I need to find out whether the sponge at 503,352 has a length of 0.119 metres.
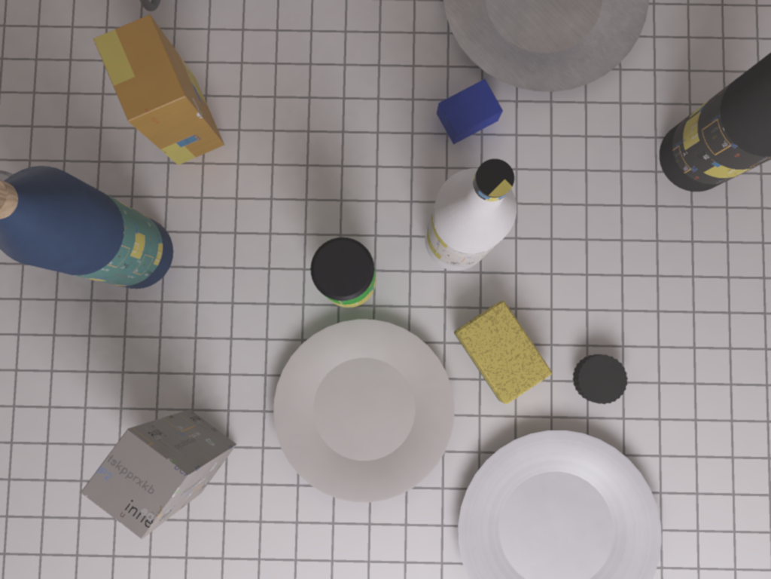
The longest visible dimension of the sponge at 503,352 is 0.101 metres.
